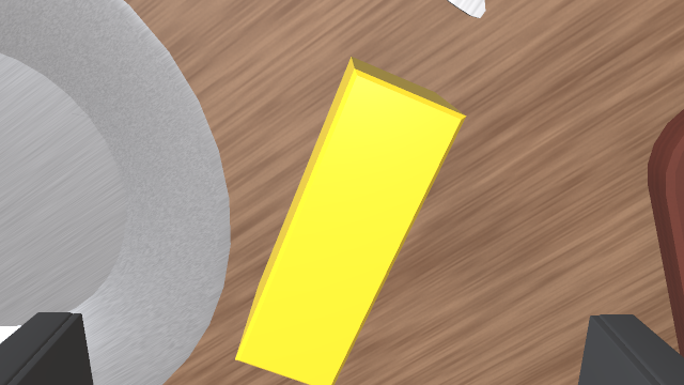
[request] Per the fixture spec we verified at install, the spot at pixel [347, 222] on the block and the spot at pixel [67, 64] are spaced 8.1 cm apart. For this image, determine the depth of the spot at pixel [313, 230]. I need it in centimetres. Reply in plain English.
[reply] Along the camera's viewing axis, the spot at pixel [313, 230] is 10.7 centimetres out.
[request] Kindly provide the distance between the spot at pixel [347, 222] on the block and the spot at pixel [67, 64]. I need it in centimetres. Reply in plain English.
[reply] A string stretched from the spot at pixel [347, 222] on the block to the spot at pixel [67, 64] would measure 8.1 centimetres.
